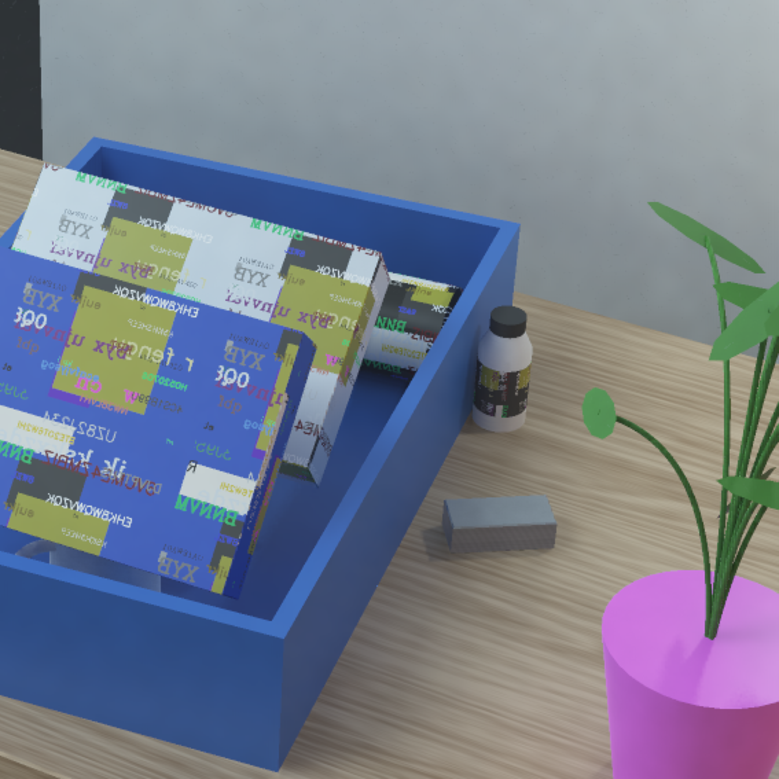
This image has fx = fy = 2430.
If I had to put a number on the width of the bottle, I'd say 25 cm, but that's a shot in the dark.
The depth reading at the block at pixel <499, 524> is 189 cm.
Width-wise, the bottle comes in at 4 cm.
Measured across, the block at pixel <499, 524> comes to 4 cm.
